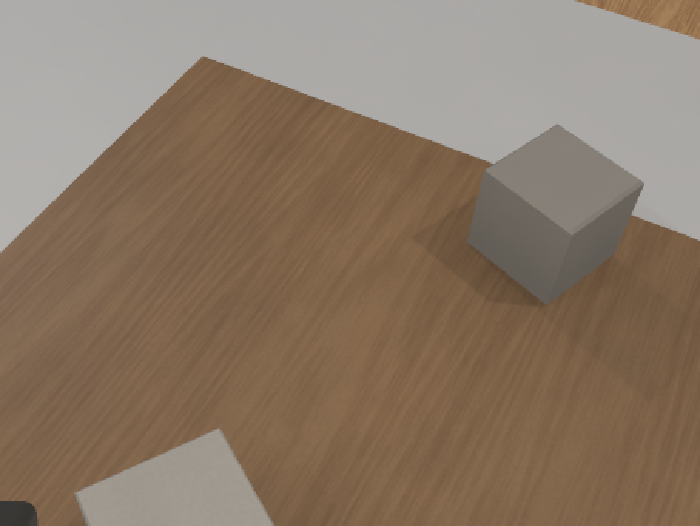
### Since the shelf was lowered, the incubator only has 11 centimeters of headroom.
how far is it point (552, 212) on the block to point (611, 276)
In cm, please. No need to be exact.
Around 4 centimeters.

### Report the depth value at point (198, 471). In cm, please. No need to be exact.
Around 18 centimeters.

